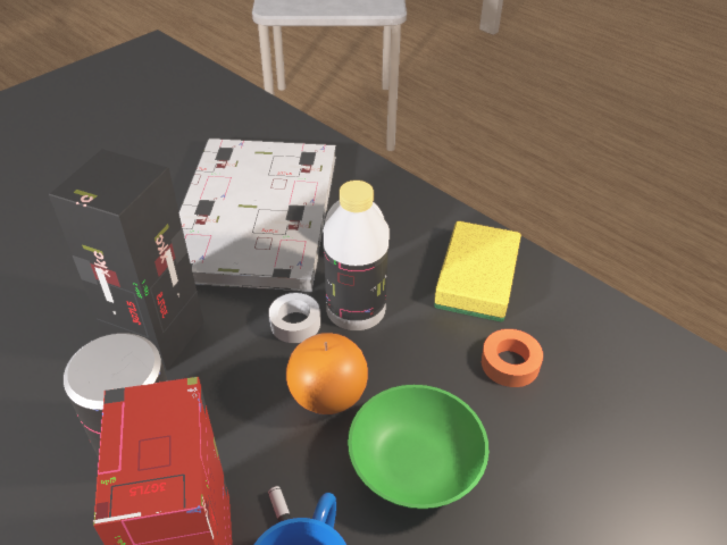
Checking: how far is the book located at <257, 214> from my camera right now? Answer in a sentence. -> I'd estimate 825 mm.
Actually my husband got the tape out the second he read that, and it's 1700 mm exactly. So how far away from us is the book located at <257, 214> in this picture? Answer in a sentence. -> You said it's 1700 mm.
